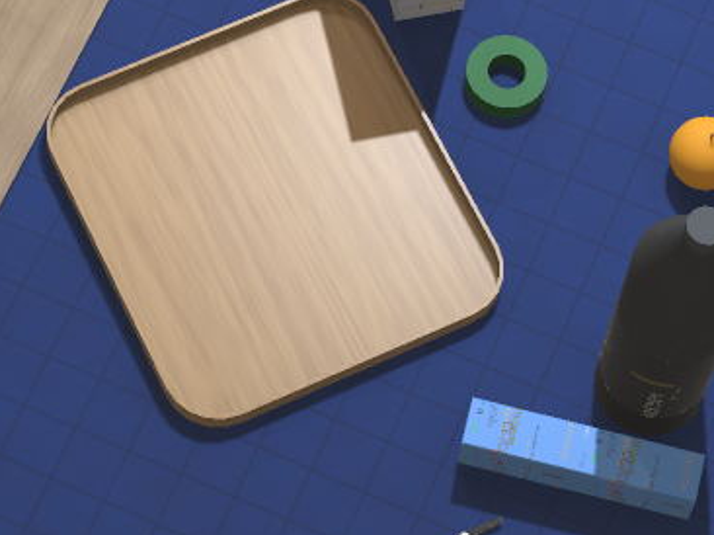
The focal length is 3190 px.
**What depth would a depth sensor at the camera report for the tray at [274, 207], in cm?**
approximately 262 cm

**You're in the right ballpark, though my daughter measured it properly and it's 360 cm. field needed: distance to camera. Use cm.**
360 cm

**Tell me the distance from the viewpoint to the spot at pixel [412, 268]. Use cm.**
approximately 358 cm

